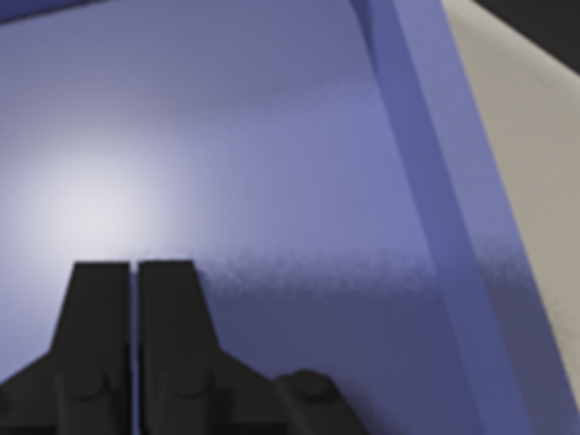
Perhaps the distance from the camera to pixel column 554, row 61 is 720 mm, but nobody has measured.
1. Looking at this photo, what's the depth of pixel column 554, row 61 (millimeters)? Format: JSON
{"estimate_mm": 159}
